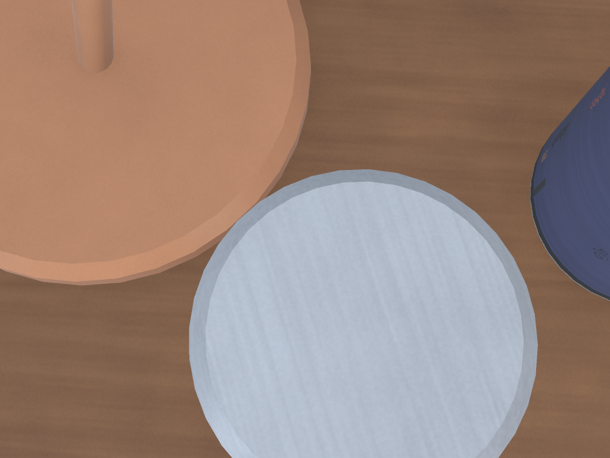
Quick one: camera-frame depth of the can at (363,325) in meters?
about 0.17 m
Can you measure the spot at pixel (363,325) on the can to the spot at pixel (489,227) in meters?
about 0.04 m
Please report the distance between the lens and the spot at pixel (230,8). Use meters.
about 0.29 m
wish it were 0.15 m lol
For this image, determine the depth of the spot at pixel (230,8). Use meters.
about 0.29 m
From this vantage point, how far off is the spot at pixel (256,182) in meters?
about 0.28 m
